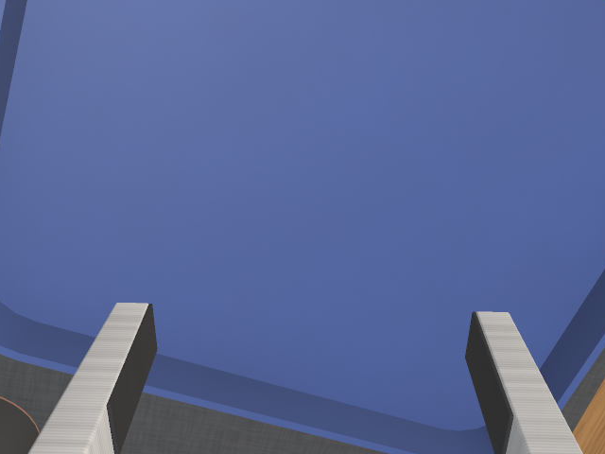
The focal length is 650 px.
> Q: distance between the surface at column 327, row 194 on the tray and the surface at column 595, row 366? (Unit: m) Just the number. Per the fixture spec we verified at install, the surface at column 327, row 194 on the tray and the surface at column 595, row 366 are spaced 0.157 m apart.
0.157
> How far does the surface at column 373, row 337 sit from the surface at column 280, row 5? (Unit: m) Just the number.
0.144
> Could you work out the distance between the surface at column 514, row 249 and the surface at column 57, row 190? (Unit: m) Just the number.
0.184
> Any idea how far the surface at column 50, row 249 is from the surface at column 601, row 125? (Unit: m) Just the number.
0.219
